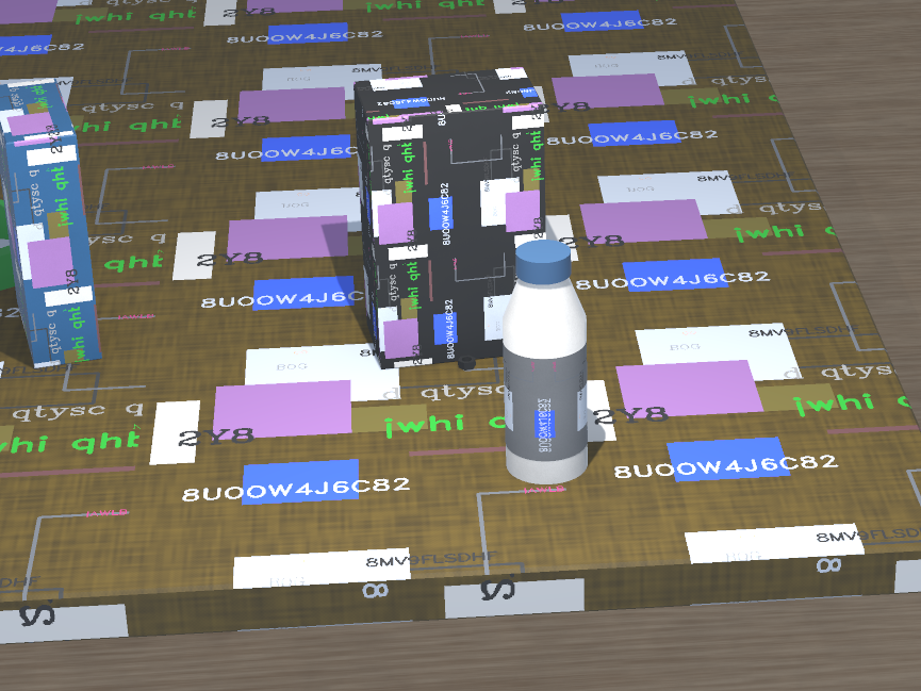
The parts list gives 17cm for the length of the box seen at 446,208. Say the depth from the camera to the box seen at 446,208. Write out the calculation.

Real size ≈ 17.0 cm, as given
Opposite edges: (447, 73), (463, 355)
Size in the image = √((463 − 447)² + (355 − 73)²) = 282 px
Focal length ≈ 2470 px
Distance from the camera = focal length × real size ÷ size in the image = 2470 × 17.0 ÷ 282 = 148.9 cm
